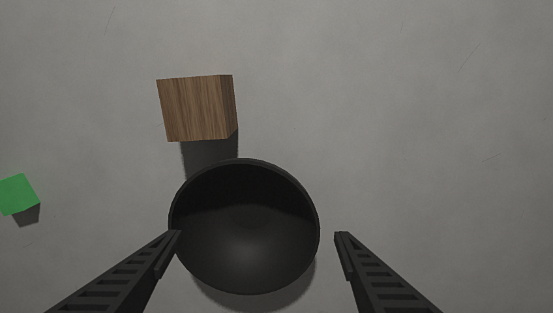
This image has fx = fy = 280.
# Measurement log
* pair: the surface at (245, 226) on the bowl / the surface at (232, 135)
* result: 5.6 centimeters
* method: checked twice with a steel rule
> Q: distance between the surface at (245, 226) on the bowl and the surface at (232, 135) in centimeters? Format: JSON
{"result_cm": 5.6}
